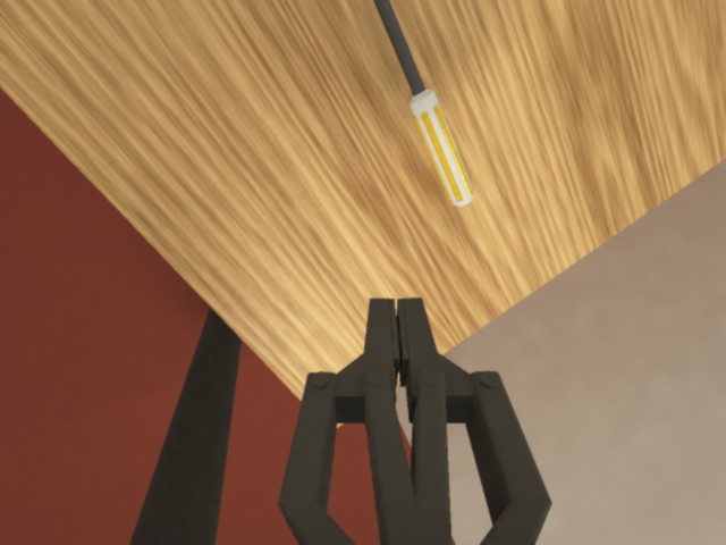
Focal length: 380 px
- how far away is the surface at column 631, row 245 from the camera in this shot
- approx. 74.2 cm
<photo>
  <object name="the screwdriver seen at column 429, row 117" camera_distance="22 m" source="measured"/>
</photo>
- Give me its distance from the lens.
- It looks closer to 21.9 cm, so I'd double-check that 22 m.
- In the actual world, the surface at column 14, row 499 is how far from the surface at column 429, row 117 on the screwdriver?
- approx. 152.6 cm
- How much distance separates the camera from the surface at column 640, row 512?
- approx. 42.3 cm
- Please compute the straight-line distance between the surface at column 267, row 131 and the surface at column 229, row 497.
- approx. 137.8 cm
